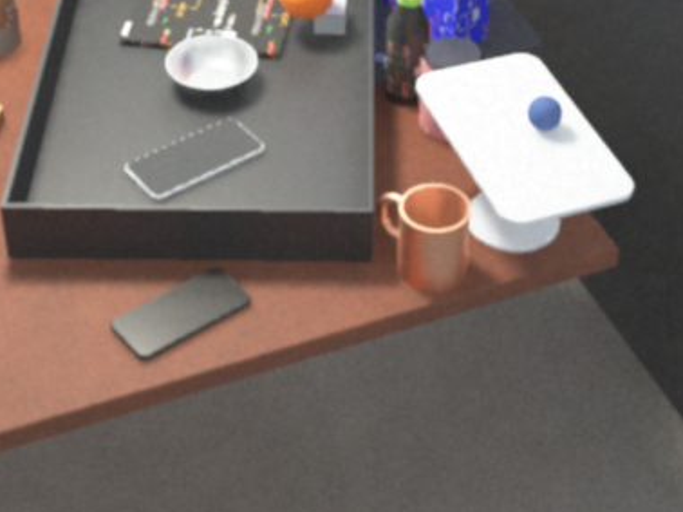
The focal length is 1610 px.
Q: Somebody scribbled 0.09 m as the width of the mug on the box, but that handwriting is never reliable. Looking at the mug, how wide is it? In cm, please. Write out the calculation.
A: Distance: about 173.0 cm
Endpoints: (394, 237), (467, 237)
Size in the image = 467 - 394 = 73 px
True size = distance * size in the image / focal length = 173.0 * 73 / 1610 = 7.8 cm
